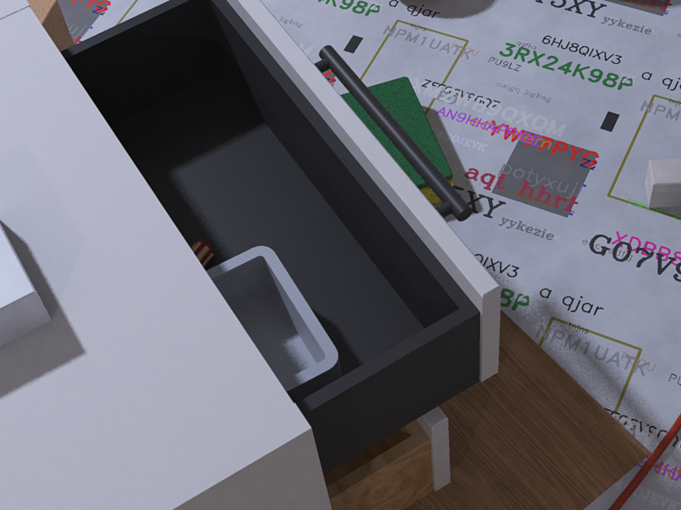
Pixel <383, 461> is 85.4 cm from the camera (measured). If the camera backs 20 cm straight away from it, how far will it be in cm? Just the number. 105.4
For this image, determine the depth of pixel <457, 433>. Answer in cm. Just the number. 98.2
